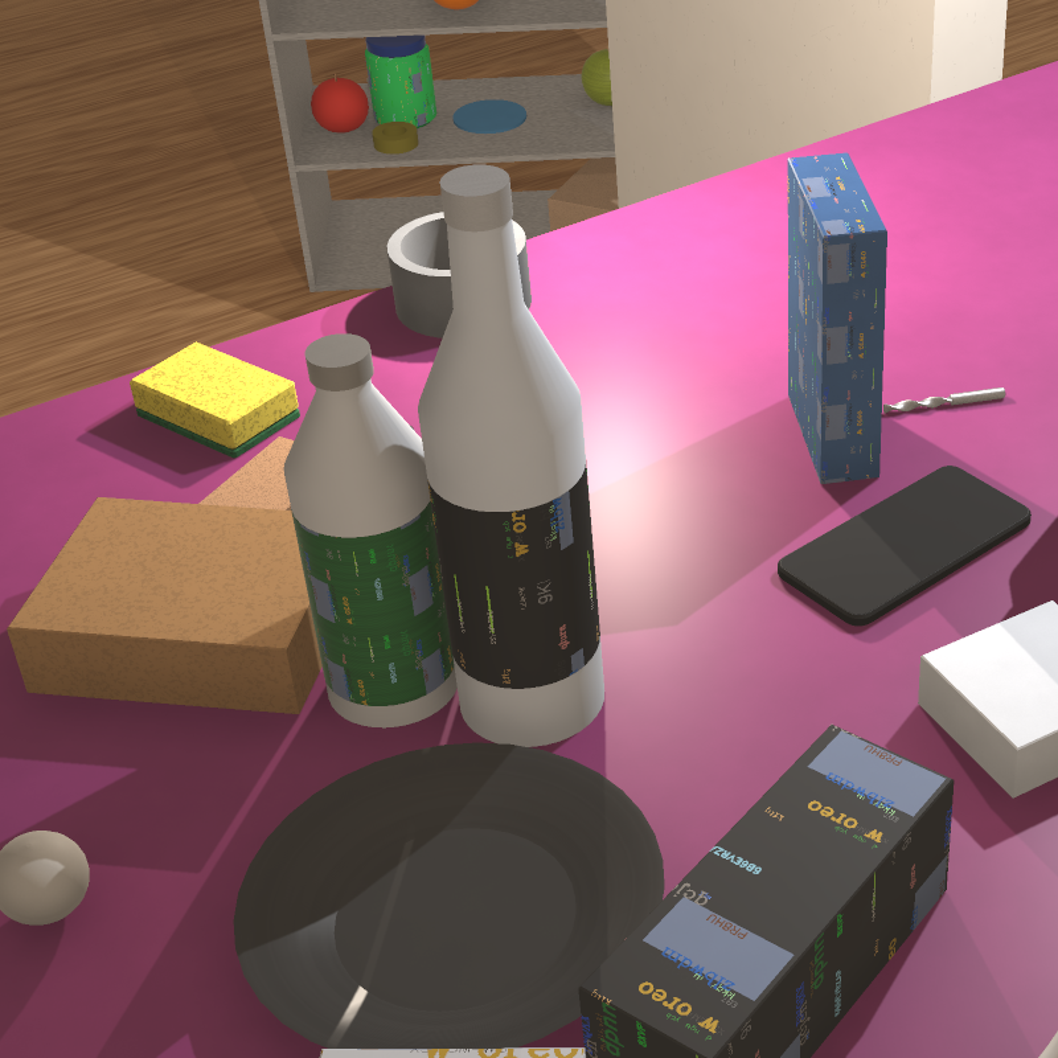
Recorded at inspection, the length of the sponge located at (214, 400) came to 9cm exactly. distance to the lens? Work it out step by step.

True size ≈ 9.0 cm (given)
Opposite edges: (145, 371), (282, 427)
Size in the image = √((282 − 145)² + (427 − 371)²) = 148 px
Focal length ≈ 1920 px
Depth = focal length × true size ÷ size in the image = 1920 × 9.0 ÷ 148 = 116.8 cm
